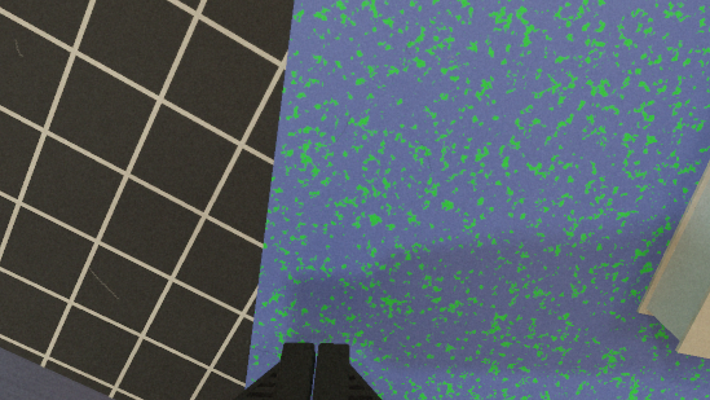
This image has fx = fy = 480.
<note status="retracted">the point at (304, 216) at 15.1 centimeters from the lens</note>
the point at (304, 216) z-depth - 13.7 centimeters
